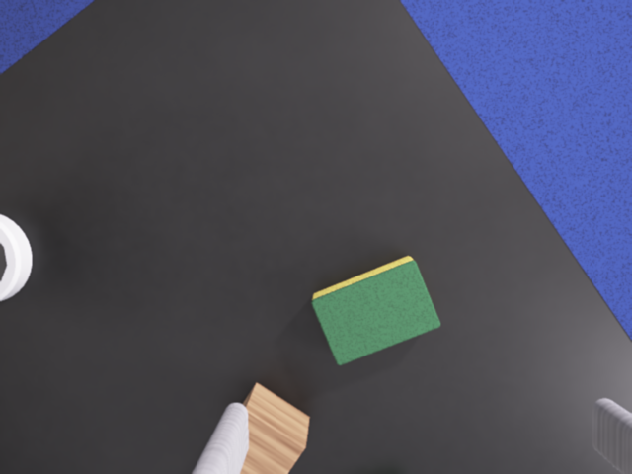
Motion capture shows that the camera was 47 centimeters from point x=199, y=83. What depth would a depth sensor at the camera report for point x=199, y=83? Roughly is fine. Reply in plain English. Based on your figure, 47 centimeters.
